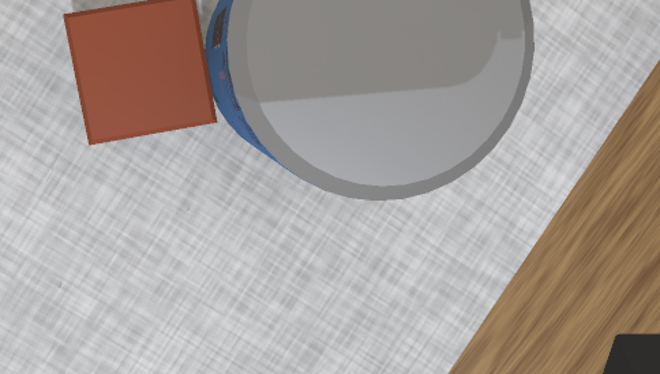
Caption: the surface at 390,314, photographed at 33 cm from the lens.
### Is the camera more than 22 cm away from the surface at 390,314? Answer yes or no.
yes

